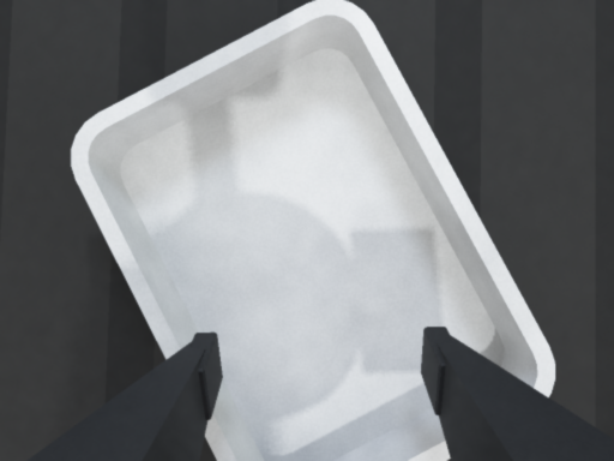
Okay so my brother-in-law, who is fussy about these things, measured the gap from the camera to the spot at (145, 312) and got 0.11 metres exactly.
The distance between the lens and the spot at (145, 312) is 0.11 metres.
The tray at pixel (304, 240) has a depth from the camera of 0.129 metres.
